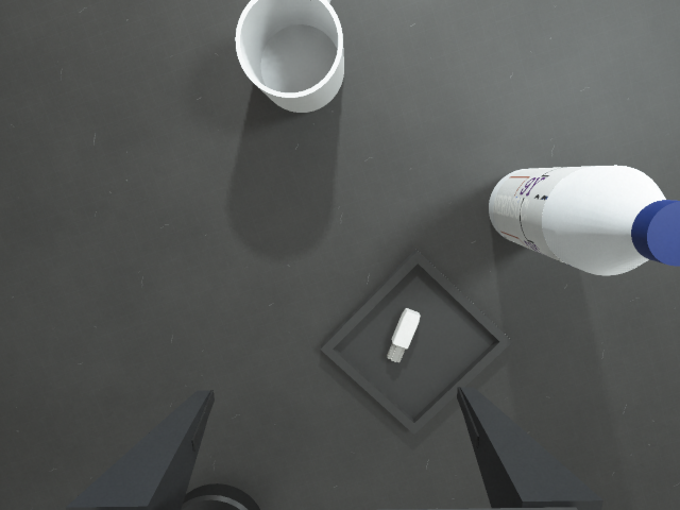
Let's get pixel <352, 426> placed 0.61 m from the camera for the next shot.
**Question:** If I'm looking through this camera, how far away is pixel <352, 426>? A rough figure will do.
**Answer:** 0.46 m

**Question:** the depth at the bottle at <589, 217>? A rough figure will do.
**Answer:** 0.27 m

